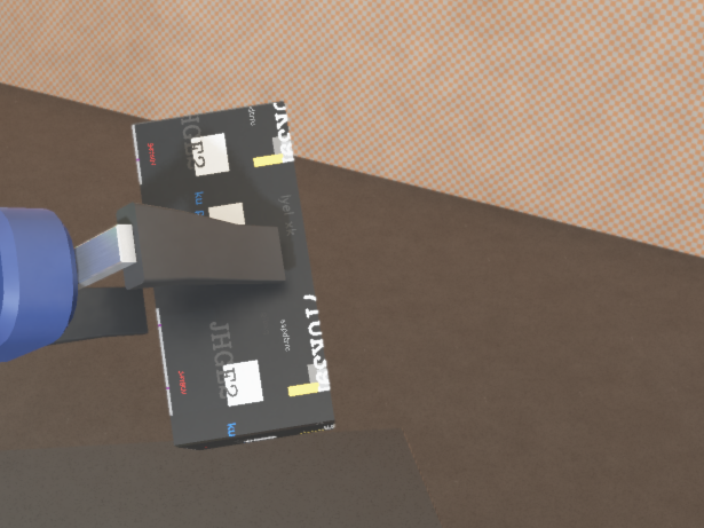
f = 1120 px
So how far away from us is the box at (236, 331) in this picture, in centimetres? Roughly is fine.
Looks like 42 cm.
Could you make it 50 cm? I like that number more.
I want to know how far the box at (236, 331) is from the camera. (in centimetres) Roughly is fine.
Looks like 42 cm.
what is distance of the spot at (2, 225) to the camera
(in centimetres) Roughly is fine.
Depth: 36 cm.
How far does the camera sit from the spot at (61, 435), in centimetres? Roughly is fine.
It's 195 cm away.
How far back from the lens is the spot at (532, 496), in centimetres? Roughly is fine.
Looks like 190 cm.
